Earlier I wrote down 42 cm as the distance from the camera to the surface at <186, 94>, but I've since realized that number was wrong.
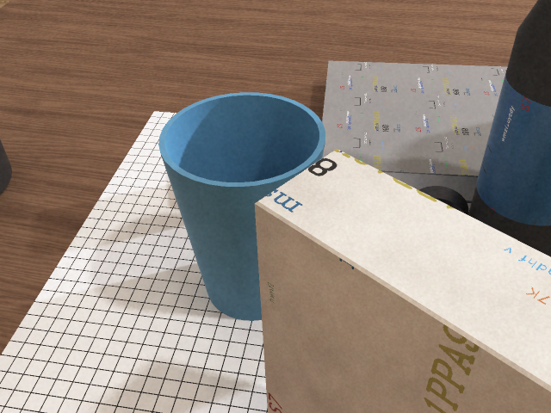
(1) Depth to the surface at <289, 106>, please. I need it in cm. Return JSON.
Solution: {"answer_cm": 30.1}
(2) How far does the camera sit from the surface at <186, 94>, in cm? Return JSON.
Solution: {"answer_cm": 52.6}
